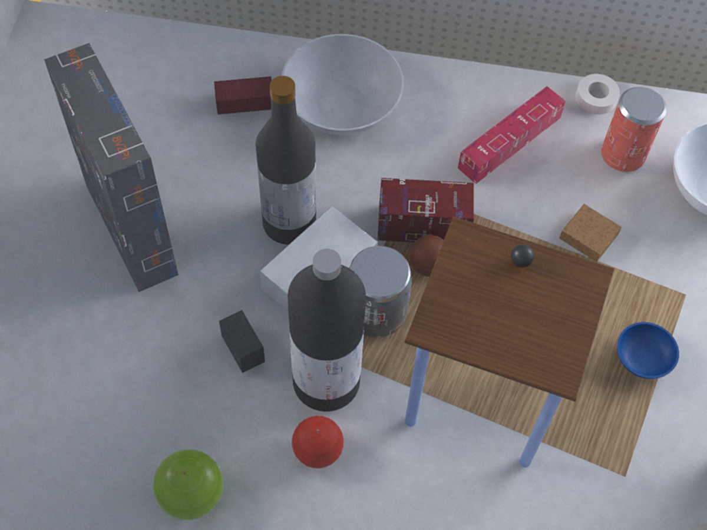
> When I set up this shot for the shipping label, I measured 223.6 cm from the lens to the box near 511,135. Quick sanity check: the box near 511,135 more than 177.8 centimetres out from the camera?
Yes
